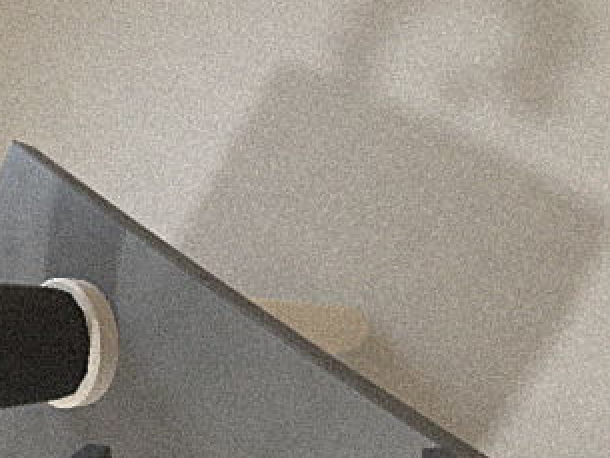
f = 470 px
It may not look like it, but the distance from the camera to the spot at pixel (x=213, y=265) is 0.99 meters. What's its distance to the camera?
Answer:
0.99 meters, going by the figure you gave.
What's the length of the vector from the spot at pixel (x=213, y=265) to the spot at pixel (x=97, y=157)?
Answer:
Straight line: 0.499 meters.
